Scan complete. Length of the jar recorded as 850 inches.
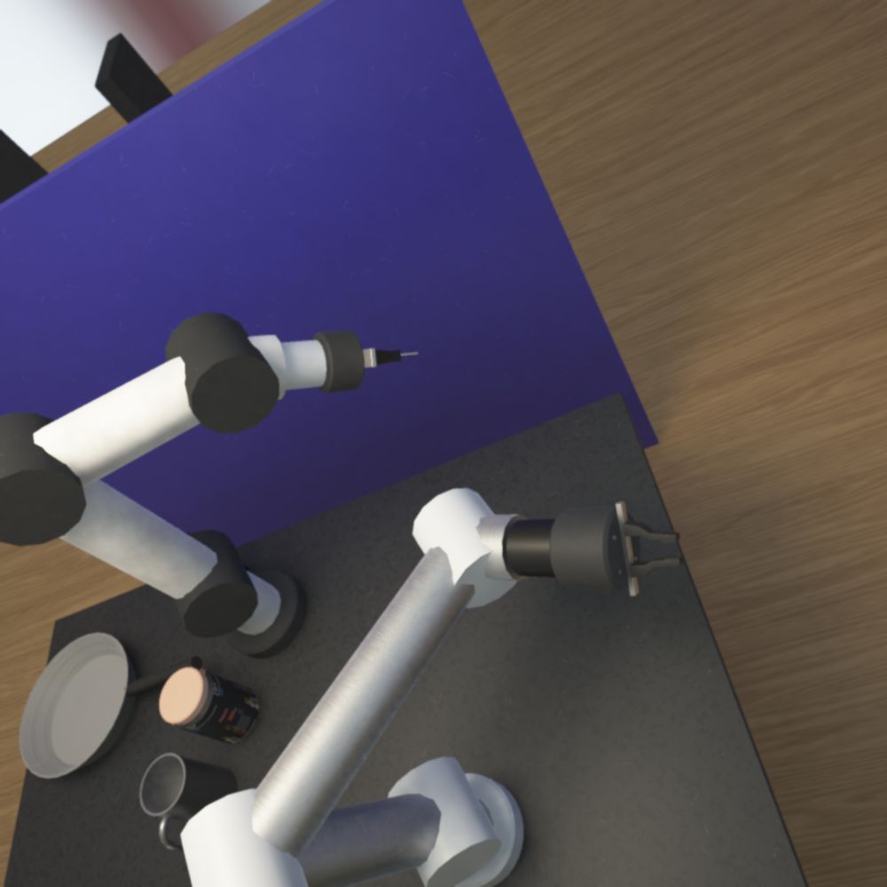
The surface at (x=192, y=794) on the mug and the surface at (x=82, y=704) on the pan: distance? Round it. About 17 inches
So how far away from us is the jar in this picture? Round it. About 42 inches
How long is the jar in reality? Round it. That 850 inches doesn't fit this picture. I'd estimate 6 inches.
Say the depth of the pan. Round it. About 52 inches
